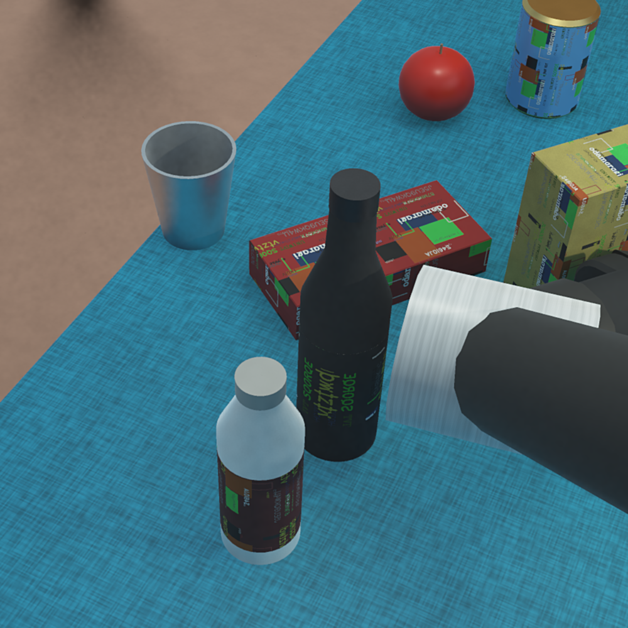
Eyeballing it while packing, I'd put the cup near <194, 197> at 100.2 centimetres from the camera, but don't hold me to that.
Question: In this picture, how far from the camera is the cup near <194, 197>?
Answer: about 89 centimetres

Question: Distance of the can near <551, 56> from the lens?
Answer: about 104 centimetres

